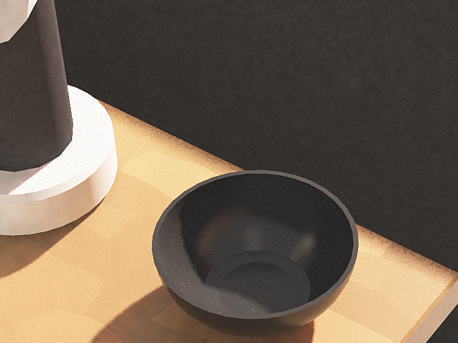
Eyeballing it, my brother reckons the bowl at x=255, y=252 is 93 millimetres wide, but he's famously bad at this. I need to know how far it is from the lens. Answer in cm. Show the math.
Real size ≈ 11.6 cm
Edges: (152, 253), (356, 253)
Size in pixels = 356 - 152 = 204 px
Focal length ≈ 1370 px
Distance from the camera = focal length · real size / size in pixels = 1370 · 11.6 / 204 = 77.9 cm
